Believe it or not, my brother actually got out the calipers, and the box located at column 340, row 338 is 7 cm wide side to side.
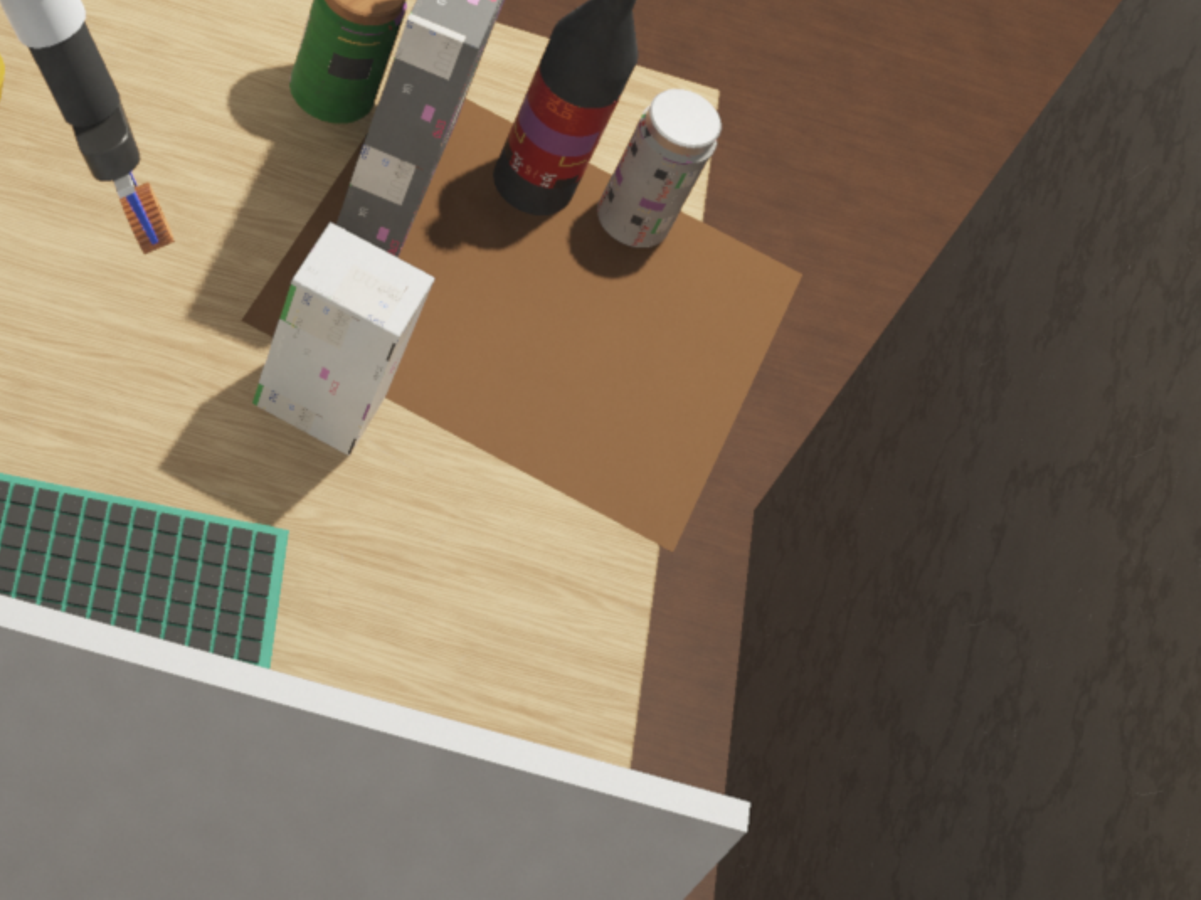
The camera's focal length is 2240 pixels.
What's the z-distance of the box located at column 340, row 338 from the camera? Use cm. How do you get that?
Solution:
Physical size = 7.0 cm (as stated)
Opposite edges: (283, 311), (396, 367)
Size in pixels = √((396 − 283)² + (367 − 311)²) = 126 px
Depth = focal length × physical size ÷ size in pixels = 2240 × 7.0 ÷ 126 = 124.4 cm
